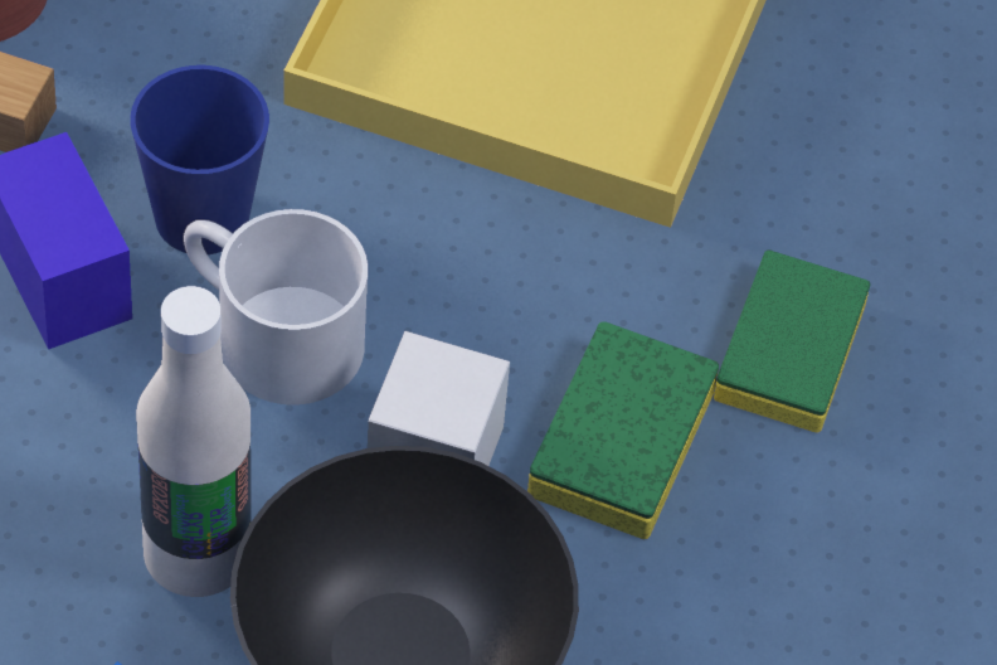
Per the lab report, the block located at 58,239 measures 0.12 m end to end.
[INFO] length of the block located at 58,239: 0.12 m
